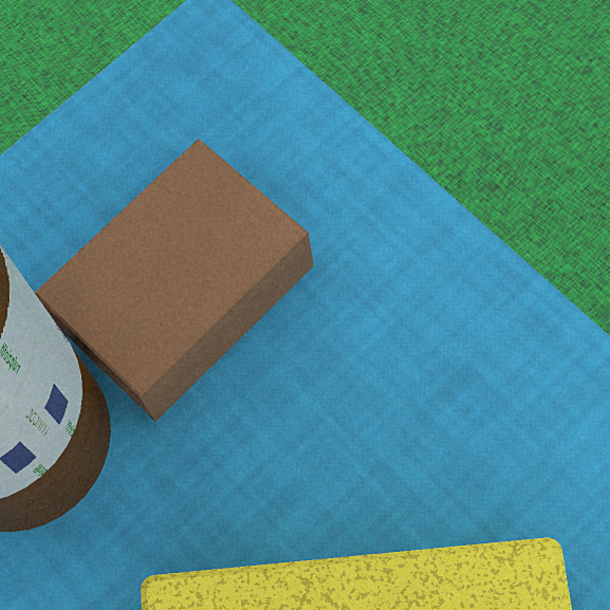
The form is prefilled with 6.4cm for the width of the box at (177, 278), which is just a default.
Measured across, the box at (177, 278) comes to 7.1cm.
